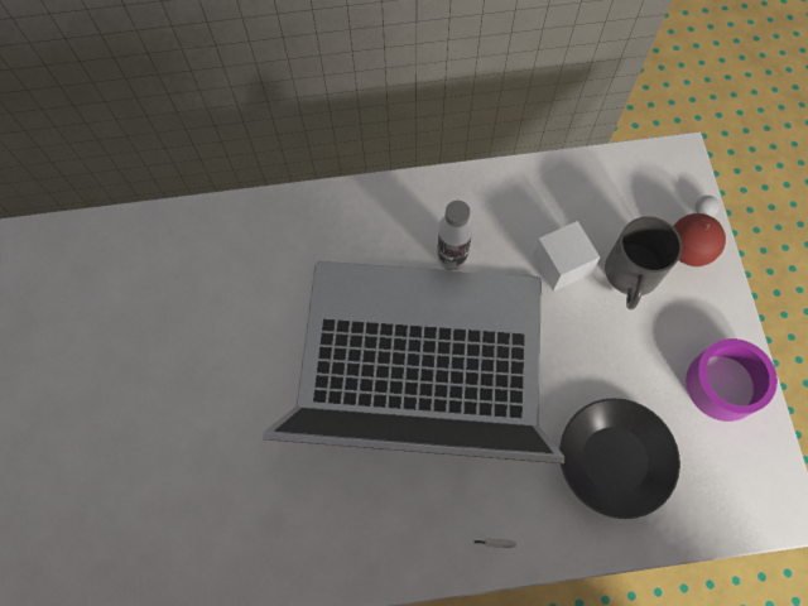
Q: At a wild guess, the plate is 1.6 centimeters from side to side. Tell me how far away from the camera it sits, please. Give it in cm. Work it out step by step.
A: True span ≈ 14.5 cm
Opposite edges: (575, 414), (664, 503)
Apparent span = √((664 - 575)² + (503 - 414)²) = 126 px
Focal length ≈ 770 px
Distance = focal length · true span / apparent span = 770 · 14.5 / 126 = 88.6 cm
